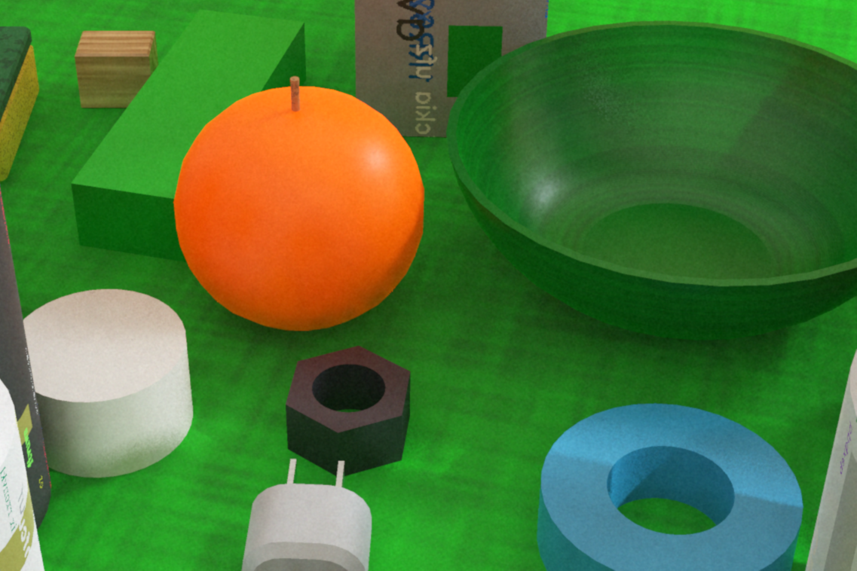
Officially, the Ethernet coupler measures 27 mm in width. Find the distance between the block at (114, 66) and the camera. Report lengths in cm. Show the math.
True span: about 2.9 cm
Edge pixels: (76, 69), (154, 69)
Span in the image = 154 - 76 = 78 px
Focal length: about 1630 px
Depth = focal length * true span / span in the image = 1630 * 2.9 / 78 = 60.6 cm
